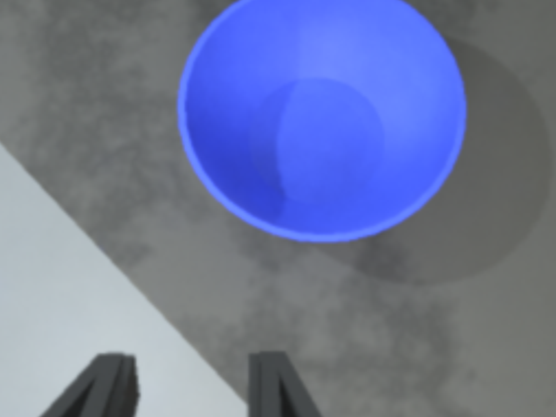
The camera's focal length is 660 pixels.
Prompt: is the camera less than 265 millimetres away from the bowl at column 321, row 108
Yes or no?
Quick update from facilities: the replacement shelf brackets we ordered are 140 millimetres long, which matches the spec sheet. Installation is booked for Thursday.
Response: No

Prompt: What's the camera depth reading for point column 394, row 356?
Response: 307 millimetres

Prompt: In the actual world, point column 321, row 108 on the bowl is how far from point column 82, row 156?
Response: 125 millimetres

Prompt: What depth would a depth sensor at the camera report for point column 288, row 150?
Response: 335 millimetres

